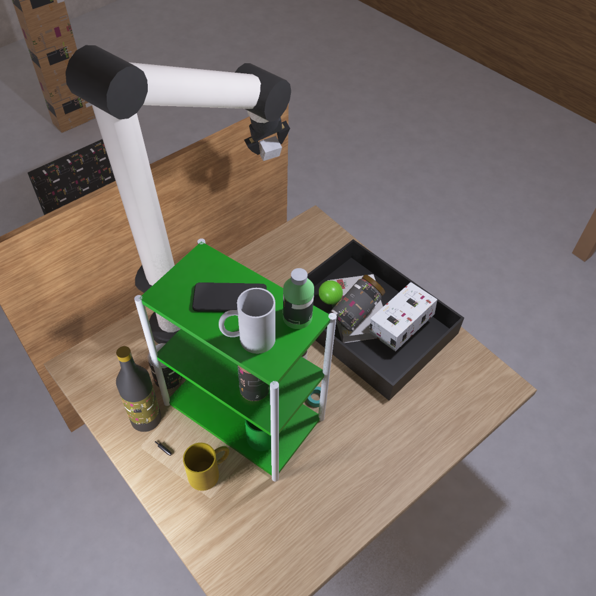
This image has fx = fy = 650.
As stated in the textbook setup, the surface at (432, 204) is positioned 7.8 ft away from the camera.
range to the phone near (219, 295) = 3.4 ft.
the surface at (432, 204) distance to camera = 7.8 ft.
